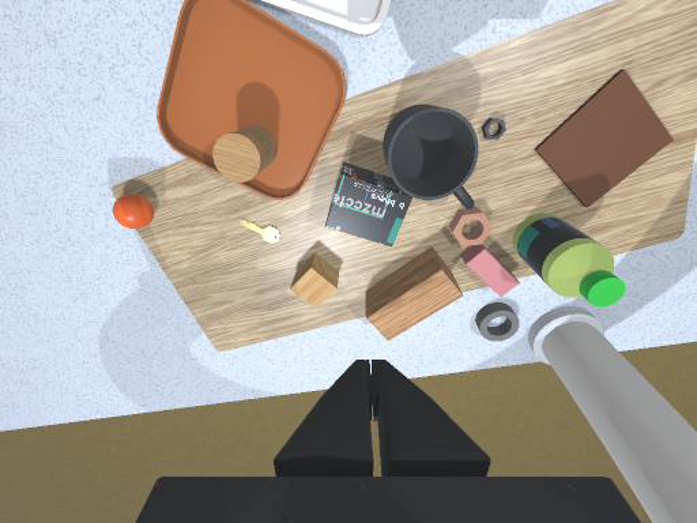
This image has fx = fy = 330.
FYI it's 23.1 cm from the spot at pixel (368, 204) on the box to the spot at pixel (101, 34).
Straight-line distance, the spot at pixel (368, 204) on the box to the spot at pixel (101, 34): 23.1 cm.
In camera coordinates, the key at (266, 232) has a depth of 30.5 cm.
